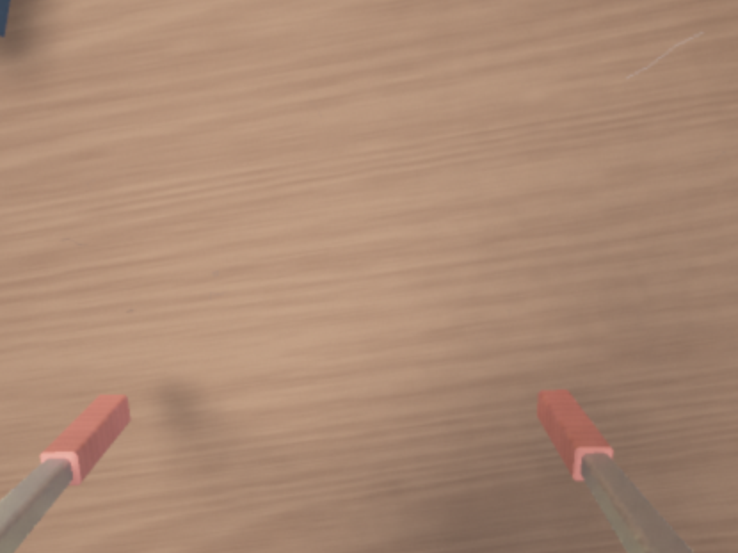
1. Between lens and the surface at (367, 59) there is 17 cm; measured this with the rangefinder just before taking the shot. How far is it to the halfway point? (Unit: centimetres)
8.5 cm
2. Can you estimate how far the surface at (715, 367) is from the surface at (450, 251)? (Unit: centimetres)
9.8 cm
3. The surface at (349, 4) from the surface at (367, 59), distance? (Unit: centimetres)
1.6 cm
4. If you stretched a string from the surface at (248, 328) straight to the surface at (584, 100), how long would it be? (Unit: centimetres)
12.5 cm
